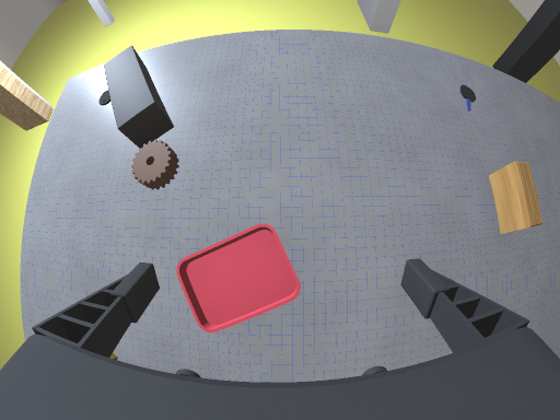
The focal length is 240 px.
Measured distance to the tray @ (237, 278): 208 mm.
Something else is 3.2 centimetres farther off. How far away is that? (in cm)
24 centimetres

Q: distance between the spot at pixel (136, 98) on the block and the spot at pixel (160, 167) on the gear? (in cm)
8.1 centimetres

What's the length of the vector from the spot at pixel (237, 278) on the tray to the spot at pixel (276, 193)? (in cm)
8.6 centimetres

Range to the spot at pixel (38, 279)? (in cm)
21.1 centimetres

